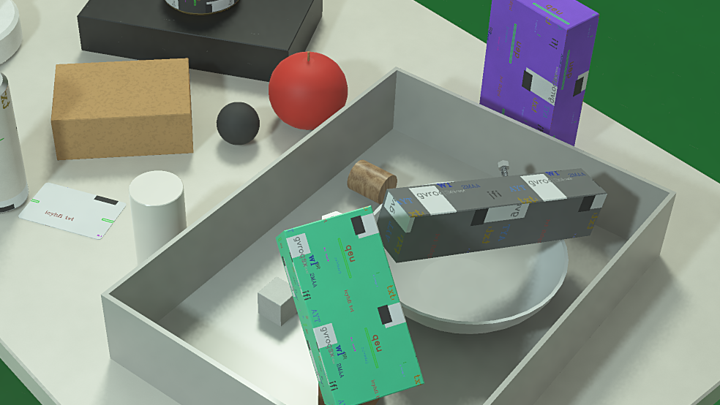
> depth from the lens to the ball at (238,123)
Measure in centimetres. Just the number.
121.5
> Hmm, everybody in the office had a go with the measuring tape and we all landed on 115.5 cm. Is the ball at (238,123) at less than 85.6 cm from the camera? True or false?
False.
